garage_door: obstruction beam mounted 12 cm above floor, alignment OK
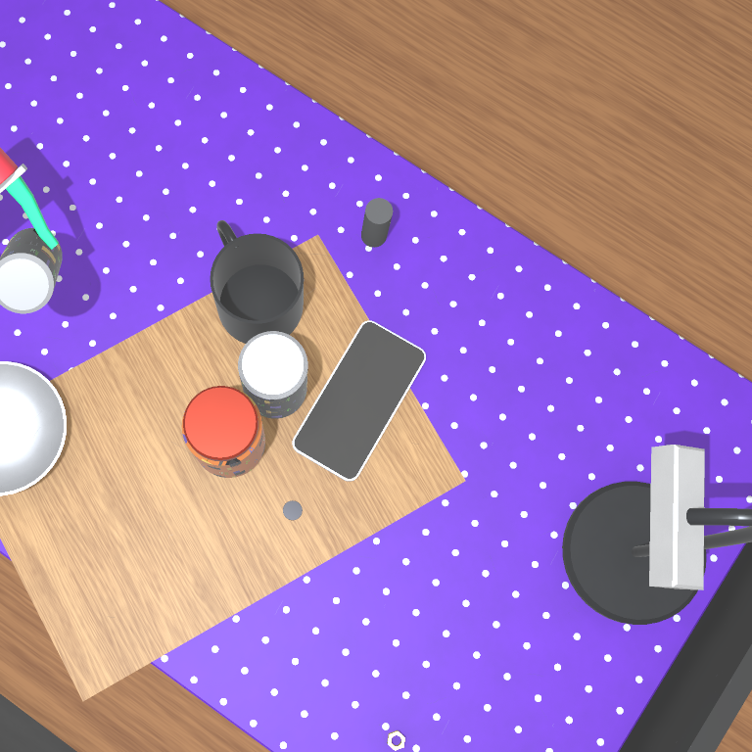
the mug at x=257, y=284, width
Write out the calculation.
Depth ~ 111.8 cm
Opposite edges: (211, 282), (303, 282)
Span in pixels = 303 - 211 = 92 px
Focal length ~ 1090 px
True span = depth * span in pixels / focal length = 111.8 * 92 / 1090 = 9.4 cm
